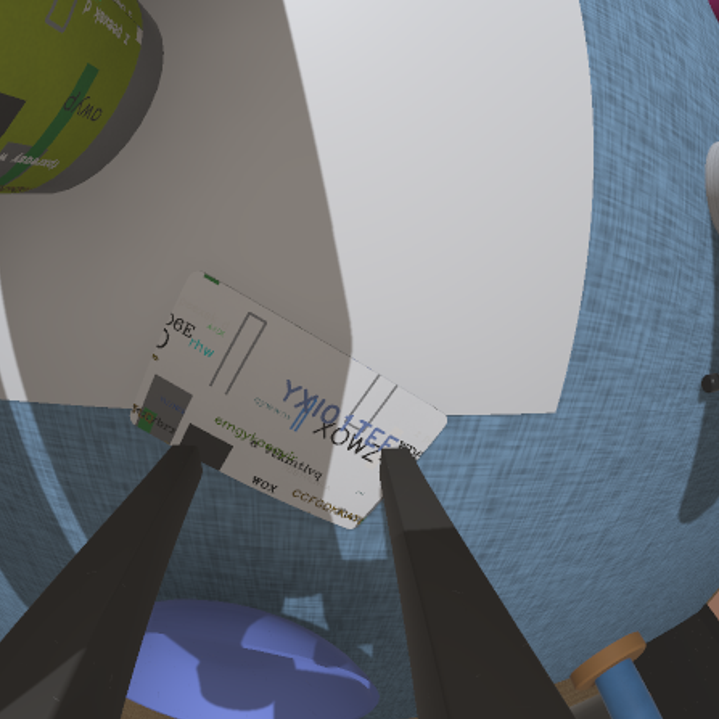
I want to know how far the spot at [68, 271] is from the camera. 0.083 m
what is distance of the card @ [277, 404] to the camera 0.103 m
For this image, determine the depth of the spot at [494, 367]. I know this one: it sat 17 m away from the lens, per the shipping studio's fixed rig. About 0.108 m, going by the photo. Is 17 m a typo?
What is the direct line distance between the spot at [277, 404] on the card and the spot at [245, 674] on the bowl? 0.183 m
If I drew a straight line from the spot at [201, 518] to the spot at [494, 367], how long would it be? 0.112 m
